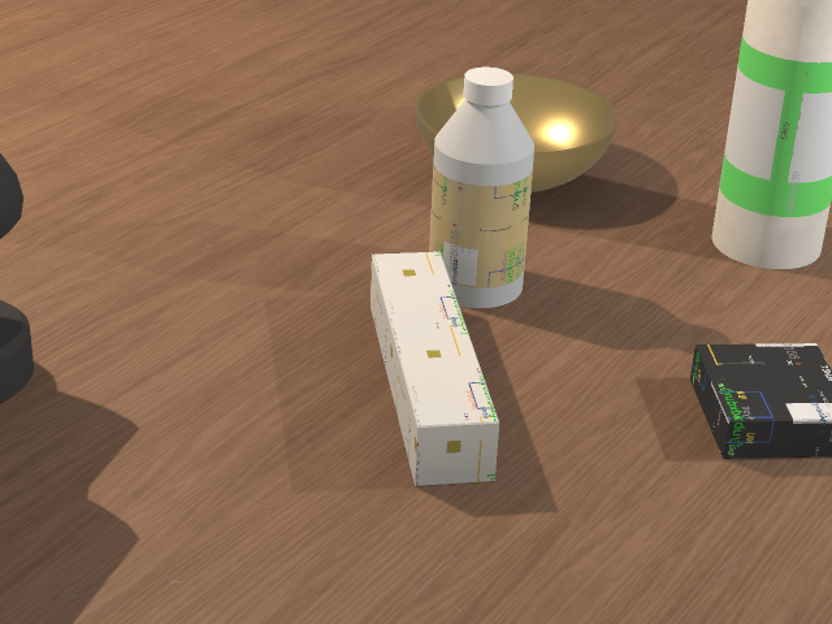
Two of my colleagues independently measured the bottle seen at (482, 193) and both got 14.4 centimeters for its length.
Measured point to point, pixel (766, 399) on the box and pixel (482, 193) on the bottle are 20.2 centimeters apart.
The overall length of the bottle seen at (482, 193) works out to 14.4 centimeters.
